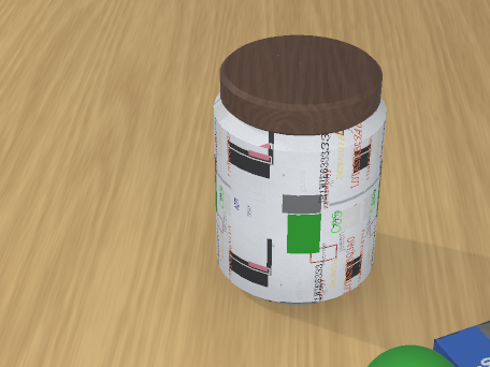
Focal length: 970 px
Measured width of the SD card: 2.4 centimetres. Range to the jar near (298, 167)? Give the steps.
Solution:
Actual span ≈ 7.5 cm
Opposite edges: (215, 170), (380, 170)
Apparent span = 380 − 215 = 165 px
Distance = focal length × actual span ÷ apparent span = 970 × 7.5 ÷ 165 = 44.1 cm
